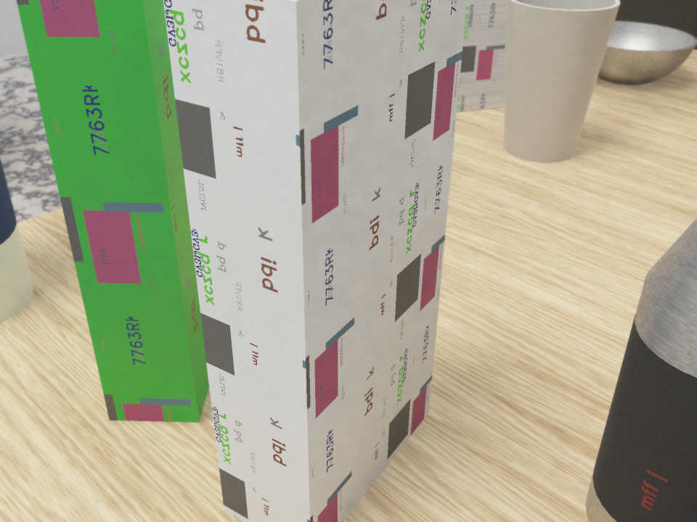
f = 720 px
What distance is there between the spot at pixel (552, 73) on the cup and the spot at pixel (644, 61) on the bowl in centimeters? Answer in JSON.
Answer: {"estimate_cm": 22}
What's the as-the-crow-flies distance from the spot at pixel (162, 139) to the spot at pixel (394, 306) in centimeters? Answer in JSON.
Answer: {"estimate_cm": 9.6}
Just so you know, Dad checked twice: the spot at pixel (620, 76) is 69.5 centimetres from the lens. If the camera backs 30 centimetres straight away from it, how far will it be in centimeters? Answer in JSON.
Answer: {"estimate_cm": 99.5}
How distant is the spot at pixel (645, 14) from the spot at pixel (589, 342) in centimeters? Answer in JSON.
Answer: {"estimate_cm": 64.1}
